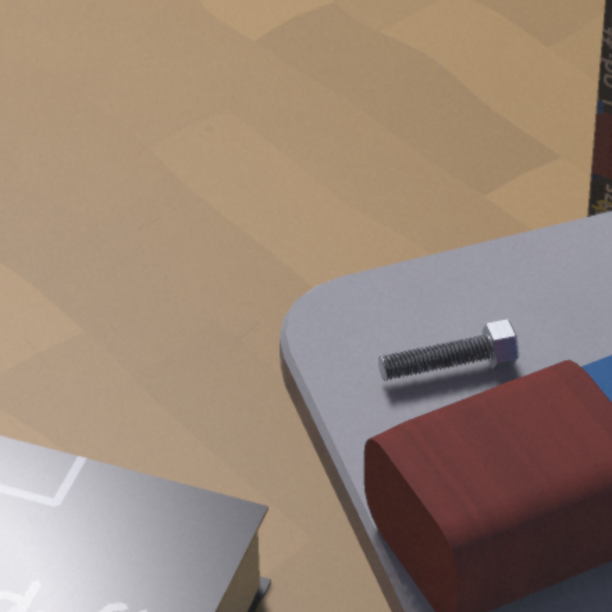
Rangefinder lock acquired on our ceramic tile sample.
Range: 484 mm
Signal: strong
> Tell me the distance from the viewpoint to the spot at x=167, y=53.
Roughly 647 mm.
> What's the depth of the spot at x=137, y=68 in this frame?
That's 643 mm.
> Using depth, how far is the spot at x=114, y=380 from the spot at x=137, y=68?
~104 mm
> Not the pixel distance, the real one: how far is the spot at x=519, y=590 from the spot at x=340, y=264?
Roughly 237 mm in a straight line.
